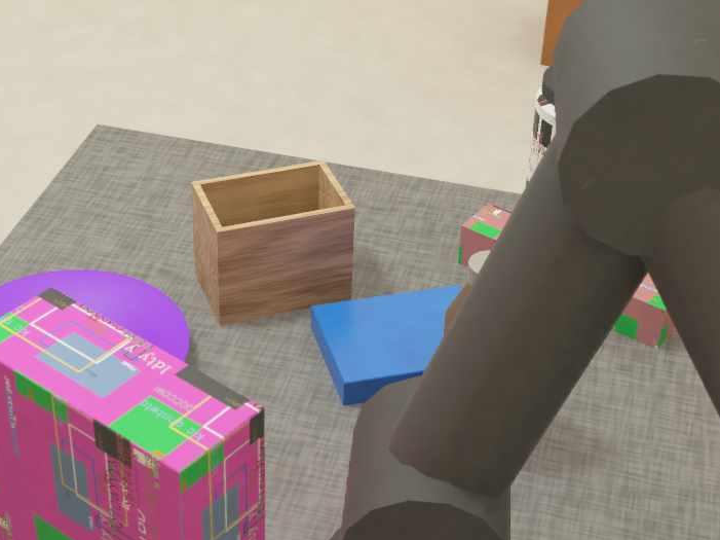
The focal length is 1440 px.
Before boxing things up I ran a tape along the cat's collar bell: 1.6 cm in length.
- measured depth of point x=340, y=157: 283.4 cm.
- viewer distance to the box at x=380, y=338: 108.1 cm.
